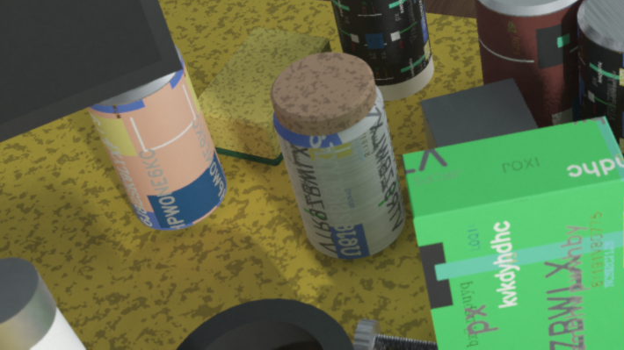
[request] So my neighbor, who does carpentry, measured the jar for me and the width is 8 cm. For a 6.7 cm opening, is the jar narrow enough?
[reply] No
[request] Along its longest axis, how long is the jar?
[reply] 16.8 cm
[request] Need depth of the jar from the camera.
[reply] 70.8 cm
